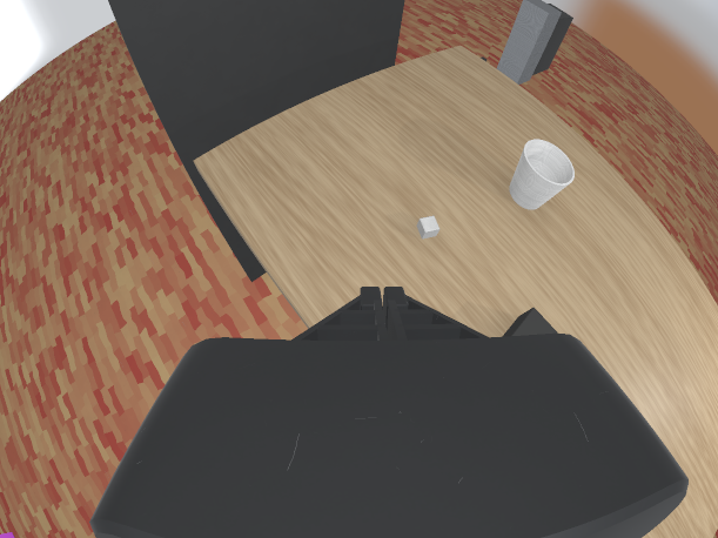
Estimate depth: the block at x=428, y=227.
It's roughly 16.1 inches from the lens.
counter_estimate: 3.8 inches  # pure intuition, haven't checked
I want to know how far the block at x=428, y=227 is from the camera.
I'd estimate 16.1 inches.
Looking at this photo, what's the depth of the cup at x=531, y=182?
The camera is 15.9 inches from the cup at x=531, y=182.
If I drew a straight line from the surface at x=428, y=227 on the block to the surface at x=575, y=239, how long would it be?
About 9.7 inches, straight-line.
